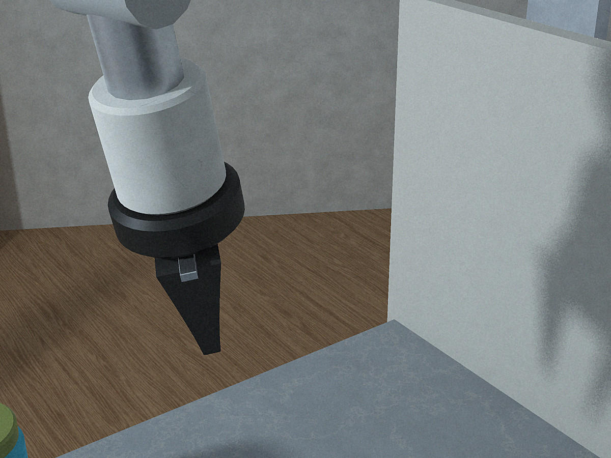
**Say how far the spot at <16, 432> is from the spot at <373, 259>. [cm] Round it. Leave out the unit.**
207

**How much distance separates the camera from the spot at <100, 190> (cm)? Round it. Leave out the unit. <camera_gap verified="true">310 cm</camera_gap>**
310

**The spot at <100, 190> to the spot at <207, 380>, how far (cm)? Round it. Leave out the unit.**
100

